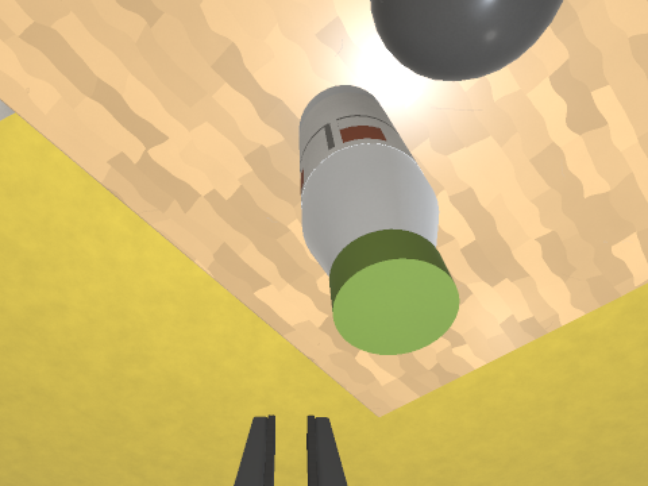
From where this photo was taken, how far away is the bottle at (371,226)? Looks like 11.6 cm.
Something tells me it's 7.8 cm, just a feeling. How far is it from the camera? 11.6 cm from the camera.
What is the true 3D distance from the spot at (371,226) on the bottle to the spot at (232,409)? That's roughly 136.1 cm.
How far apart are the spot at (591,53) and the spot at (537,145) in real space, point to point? Roughly 4.5 cm.
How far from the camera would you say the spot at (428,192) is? I'd estimate 13.4 cm.
